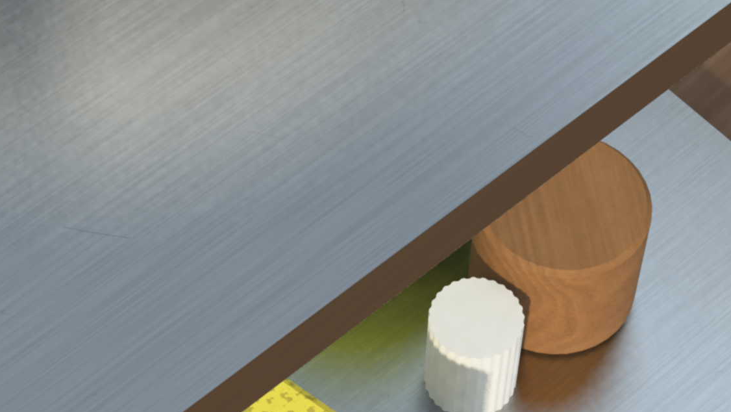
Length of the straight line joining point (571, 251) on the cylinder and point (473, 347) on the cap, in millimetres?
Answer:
About 28 mm
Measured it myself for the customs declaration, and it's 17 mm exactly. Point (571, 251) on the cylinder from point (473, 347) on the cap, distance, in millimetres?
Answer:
17 mm
